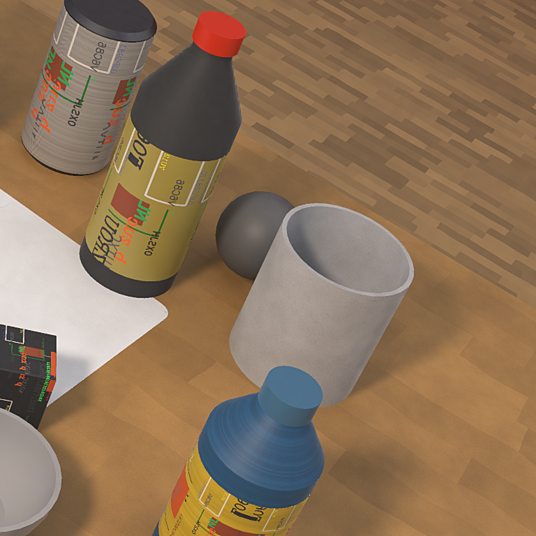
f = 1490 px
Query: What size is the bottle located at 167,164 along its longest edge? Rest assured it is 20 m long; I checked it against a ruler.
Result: Roughly 19.8 cm. The 20 m figure must have the wrong number or unit.
